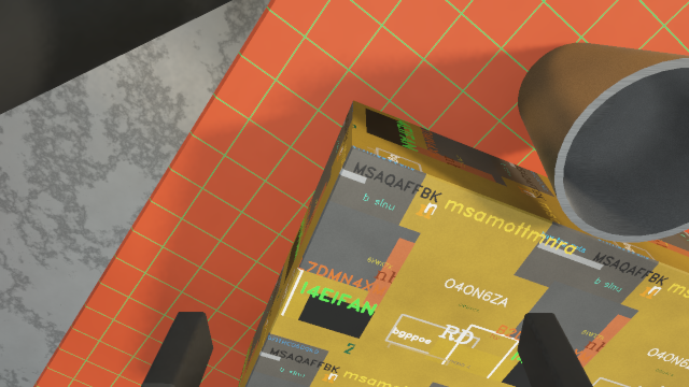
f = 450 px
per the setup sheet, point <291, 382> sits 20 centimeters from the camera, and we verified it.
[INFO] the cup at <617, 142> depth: 17.2 centimeters.
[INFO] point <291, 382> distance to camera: 20 centimeters.
